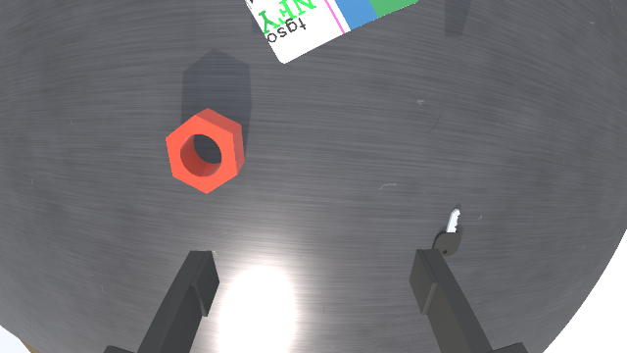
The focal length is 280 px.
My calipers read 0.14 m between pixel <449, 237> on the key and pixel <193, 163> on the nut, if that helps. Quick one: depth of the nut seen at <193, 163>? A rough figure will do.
Roughly 0.12 m.
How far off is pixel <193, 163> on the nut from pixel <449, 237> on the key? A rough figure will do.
0.14 m.
